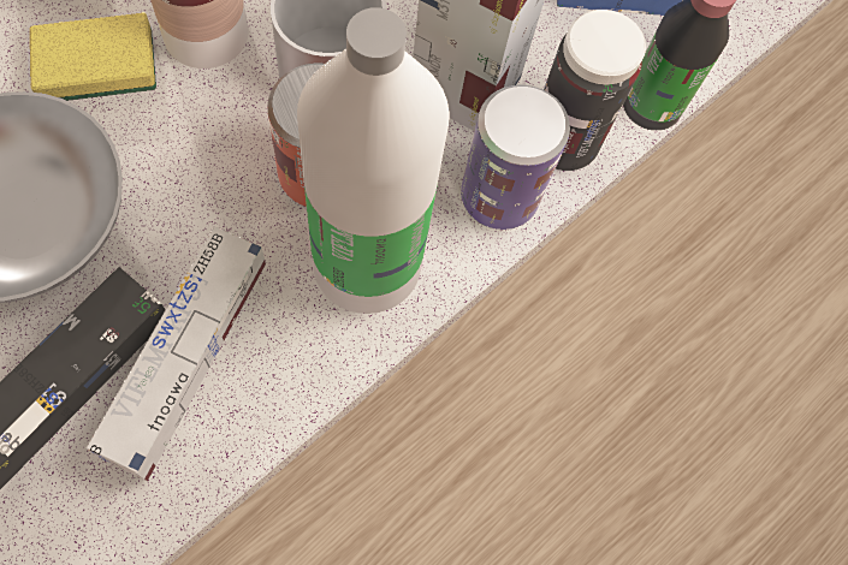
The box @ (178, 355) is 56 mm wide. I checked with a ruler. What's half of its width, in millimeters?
28 mm
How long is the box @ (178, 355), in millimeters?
221 mm
